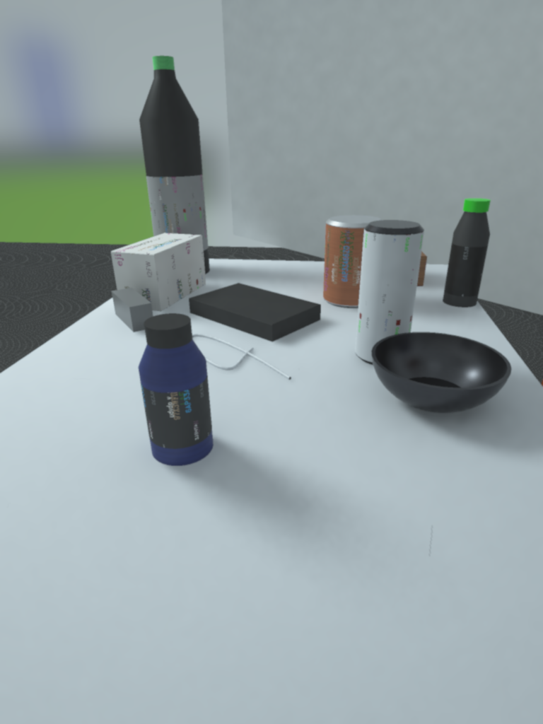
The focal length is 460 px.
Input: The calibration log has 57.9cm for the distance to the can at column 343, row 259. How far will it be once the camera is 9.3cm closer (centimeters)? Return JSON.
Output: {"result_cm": 48.6}
